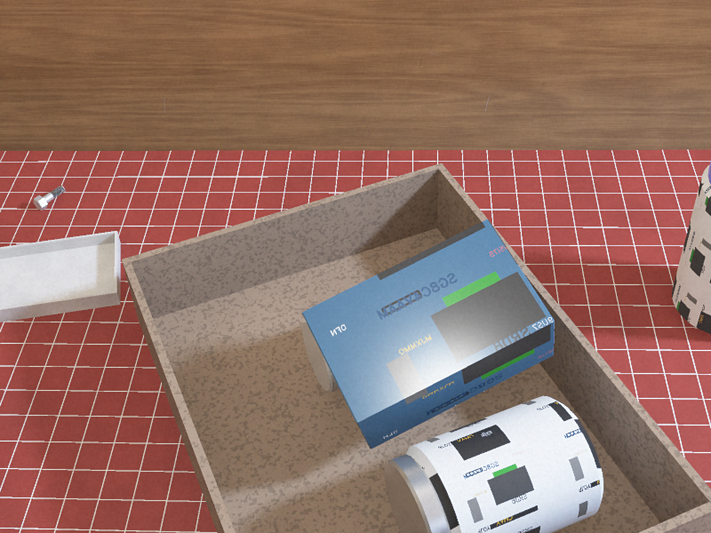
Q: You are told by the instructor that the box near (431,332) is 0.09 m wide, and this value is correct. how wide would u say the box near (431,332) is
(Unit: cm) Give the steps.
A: True size = 9.0 cm (your figure)
Answer: 9.0 cm
